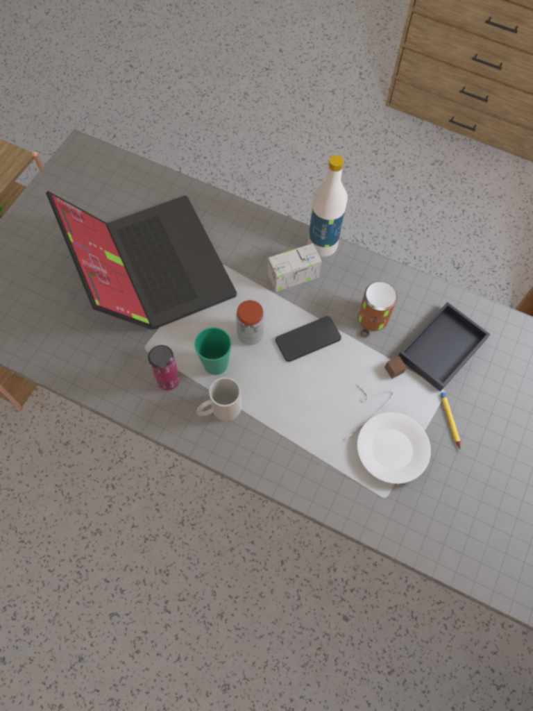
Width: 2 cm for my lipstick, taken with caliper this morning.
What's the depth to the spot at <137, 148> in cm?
The distance from the camera to the spot at <137, 148> is 288 cm.
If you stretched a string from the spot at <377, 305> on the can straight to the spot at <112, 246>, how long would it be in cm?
As the crow flies, the spot at <377, 305> on the can to the spot at <112, 246> is 65 cm.
